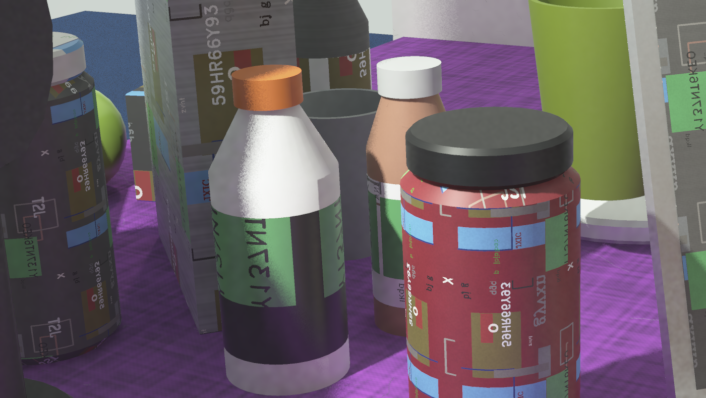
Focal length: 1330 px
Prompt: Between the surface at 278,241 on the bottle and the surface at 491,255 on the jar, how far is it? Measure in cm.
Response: 12.8

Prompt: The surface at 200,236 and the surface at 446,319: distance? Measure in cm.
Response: 19.4

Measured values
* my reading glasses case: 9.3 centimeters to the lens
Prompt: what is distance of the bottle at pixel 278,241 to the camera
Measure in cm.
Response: 56.6

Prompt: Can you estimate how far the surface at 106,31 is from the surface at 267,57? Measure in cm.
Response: 588.2

